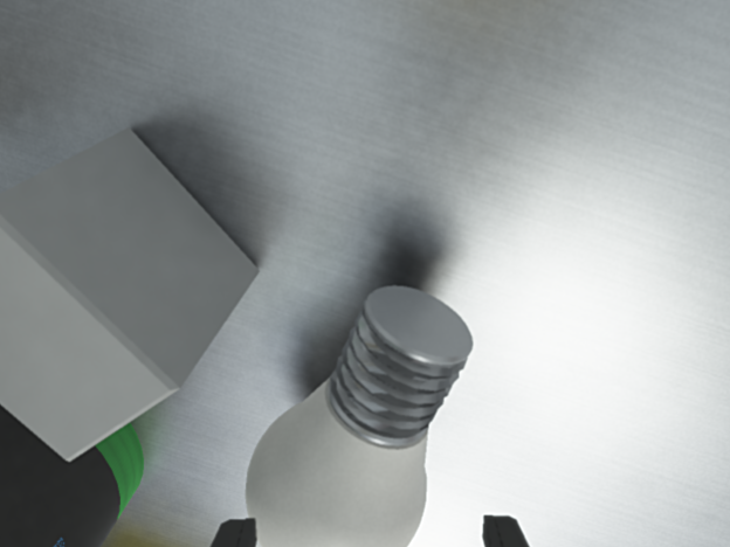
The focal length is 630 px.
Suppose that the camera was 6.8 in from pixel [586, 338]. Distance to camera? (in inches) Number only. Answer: 6.8
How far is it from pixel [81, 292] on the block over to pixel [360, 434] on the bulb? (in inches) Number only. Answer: 2.7
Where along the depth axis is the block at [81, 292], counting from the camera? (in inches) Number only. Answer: 4.9
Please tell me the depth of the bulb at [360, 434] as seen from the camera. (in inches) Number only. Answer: 5.9
